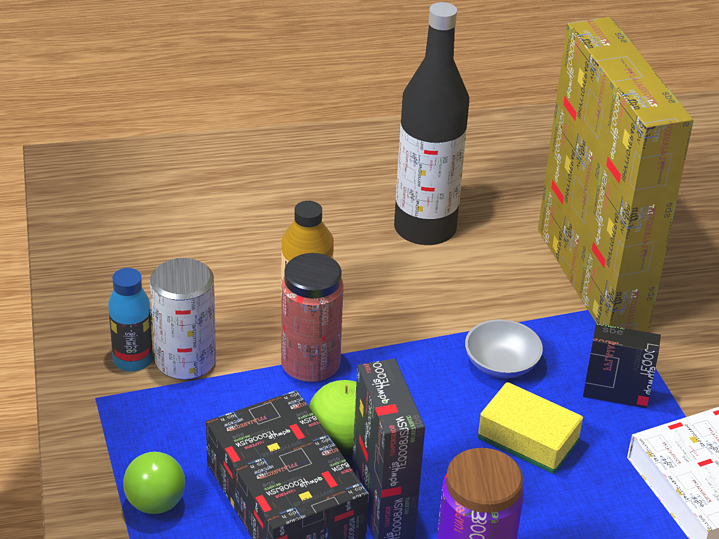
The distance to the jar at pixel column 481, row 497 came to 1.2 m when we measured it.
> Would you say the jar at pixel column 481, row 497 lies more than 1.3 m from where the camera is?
No
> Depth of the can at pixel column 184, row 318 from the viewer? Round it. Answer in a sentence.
In camera coordinates, the can at pixel column 184, row 318 has a depth of 1.4 m.
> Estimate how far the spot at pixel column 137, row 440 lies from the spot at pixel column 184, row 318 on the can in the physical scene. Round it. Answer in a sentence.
Measured point to point, the spot at pixel column 184, row 318 on the can and the spot at pixel column 137, row 440 are 0.1 m apart.
